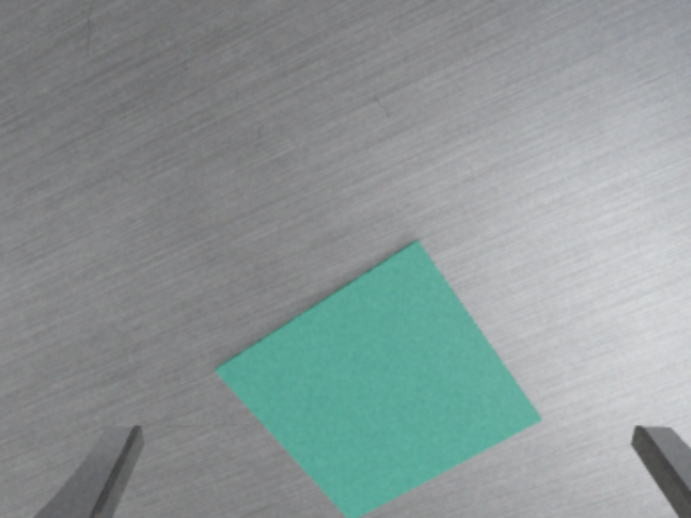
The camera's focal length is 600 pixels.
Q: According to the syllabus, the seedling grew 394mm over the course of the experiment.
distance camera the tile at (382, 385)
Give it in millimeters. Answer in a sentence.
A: The tile at (382, 385) has a depth from the camera of 258mm.
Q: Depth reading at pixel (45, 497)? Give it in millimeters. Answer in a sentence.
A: The camera is separated from pixel (45, 497) by 281mm.
